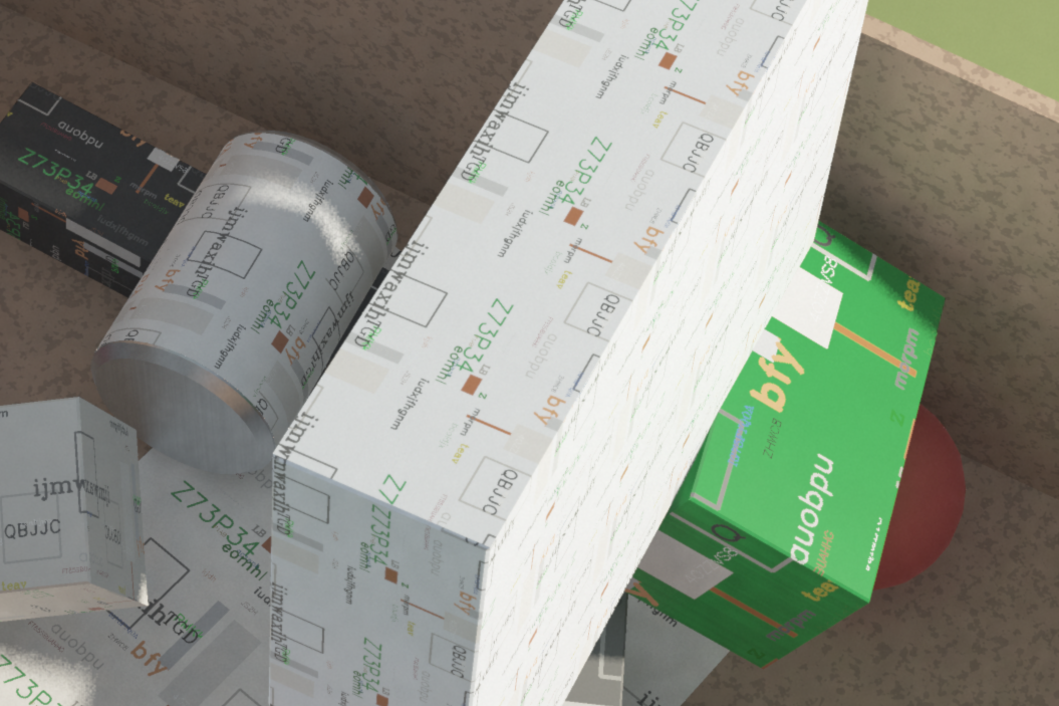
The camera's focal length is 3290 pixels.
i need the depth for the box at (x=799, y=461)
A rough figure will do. Roughly 1.08 metres.
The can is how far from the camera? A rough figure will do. Roughly 1.17 metres.
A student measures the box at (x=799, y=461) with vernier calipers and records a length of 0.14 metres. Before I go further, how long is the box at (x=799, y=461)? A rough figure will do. 0.14 metres.
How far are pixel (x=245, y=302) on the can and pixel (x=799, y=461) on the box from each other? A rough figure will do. Roughly 0.21 metres.
